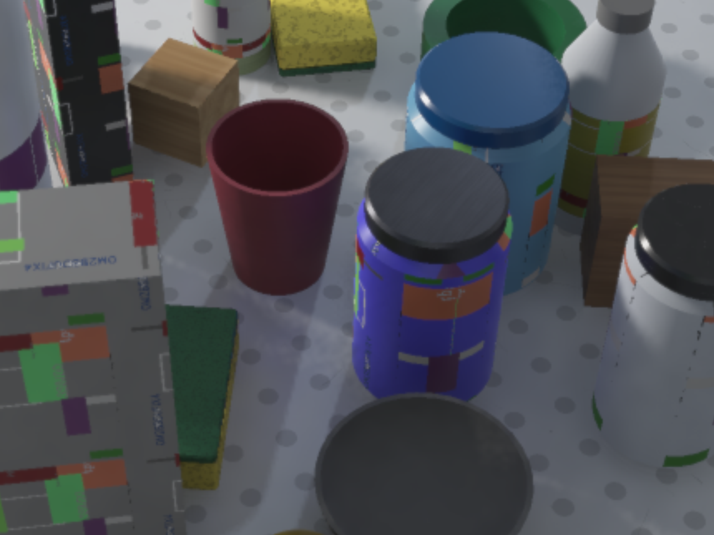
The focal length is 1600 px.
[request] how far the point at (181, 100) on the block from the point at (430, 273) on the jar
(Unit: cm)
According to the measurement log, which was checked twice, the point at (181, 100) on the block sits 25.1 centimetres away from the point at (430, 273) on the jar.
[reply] 25.1 centimetres
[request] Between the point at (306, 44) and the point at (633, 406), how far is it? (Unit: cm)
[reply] 35.6 centimetres
